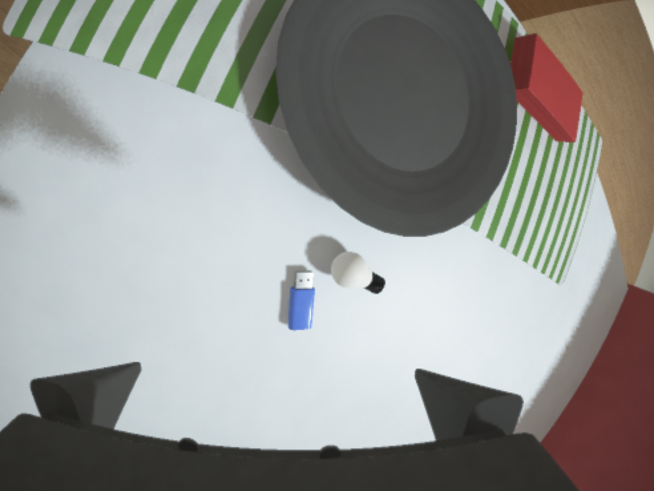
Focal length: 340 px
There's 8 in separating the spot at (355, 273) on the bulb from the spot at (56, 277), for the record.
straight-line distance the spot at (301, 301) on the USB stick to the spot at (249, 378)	3 in.
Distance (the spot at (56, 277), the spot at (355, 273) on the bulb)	8 in.
